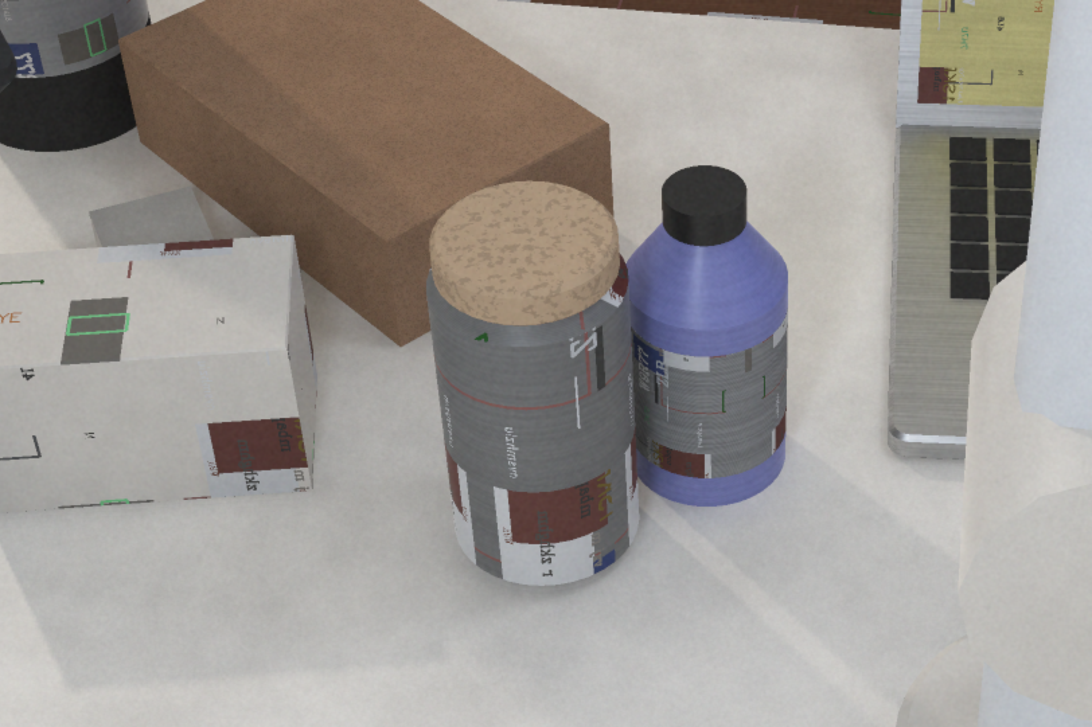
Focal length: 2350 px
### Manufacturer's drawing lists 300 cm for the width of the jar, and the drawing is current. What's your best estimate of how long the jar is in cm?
14.8 cm.

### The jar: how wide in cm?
That 300 cm doesn't fit this picture. I'd estimate 6.7 cm.

